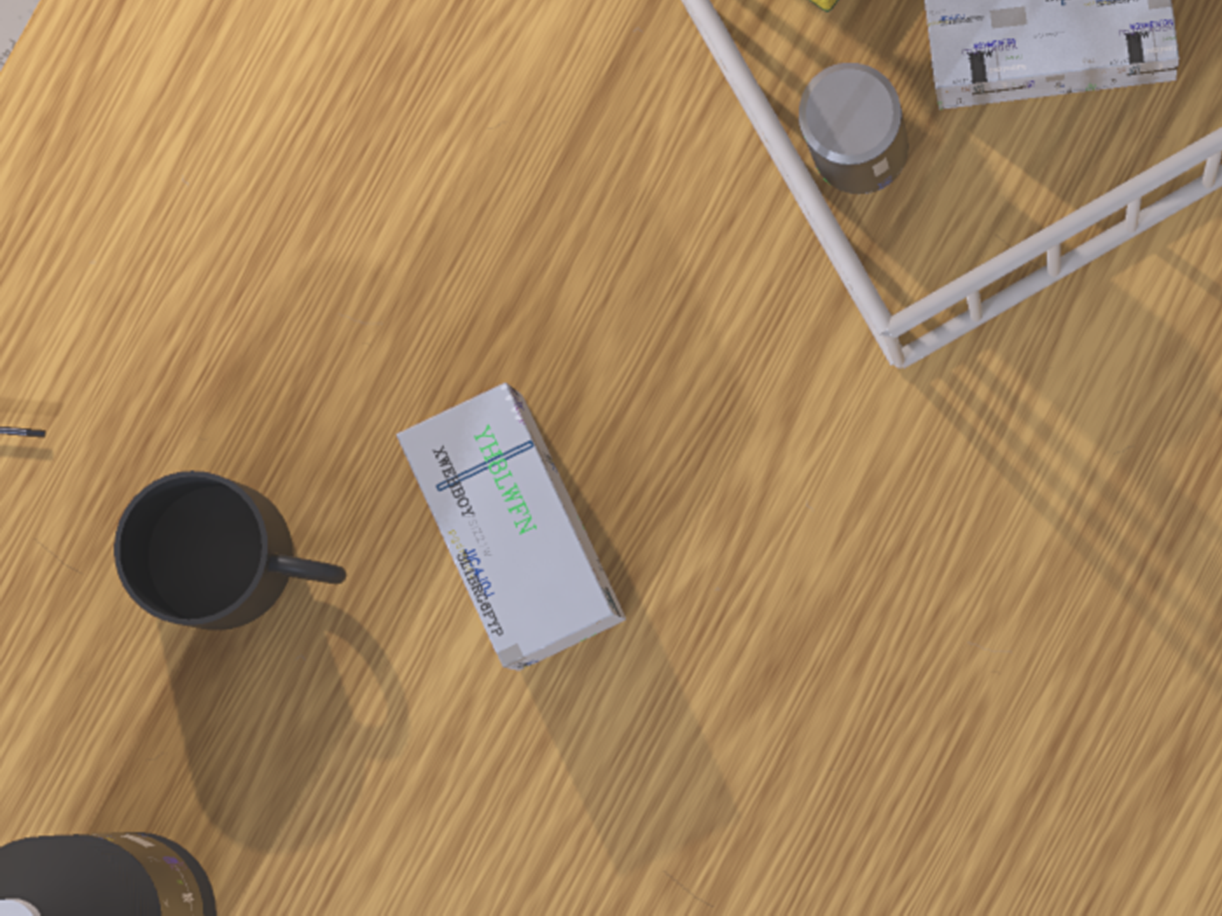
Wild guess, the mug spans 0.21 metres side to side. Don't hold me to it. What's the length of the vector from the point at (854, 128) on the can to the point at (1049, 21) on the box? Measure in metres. About 0.13 metres apart.
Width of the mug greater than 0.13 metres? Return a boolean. False
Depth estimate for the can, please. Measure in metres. Close to 2.44 metres.
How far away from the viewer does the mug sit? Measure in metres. About 2.54 metres.
